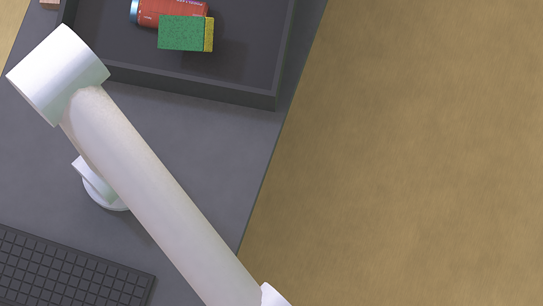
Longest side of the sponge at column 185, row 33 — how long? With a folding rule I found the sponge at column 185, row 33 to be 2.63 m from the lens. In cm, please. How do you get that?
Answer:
Depth ≈ 263.0 cm, as given
Endpoints: (158, 31), (213, 34)
Span in pixels = √((213 − 158)² + (34 − 31)²) = 55 px
Focal length ≈ 1500 px
Actual span = depth × span in pixels / focal length = 263.0 × 55 / 1500 = 9.6 cm
